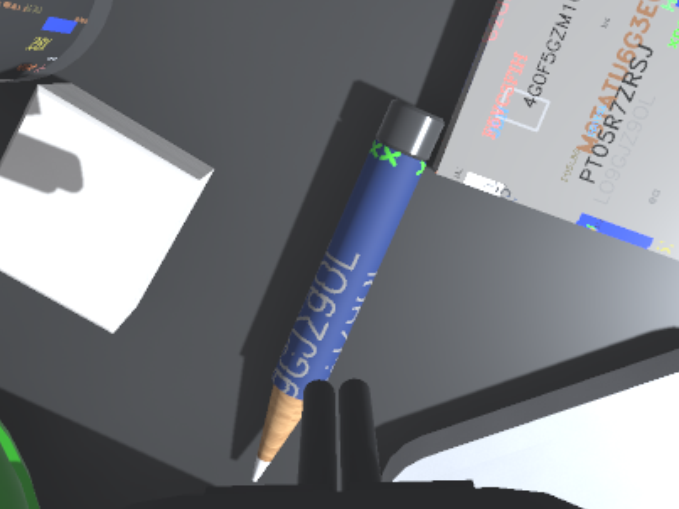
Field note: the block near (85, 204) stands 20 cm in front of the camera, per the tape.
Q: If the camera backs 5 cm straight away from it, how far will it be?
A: 25 cm
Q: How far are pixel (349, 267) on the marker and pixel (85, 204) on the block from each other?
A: 7.6 cm
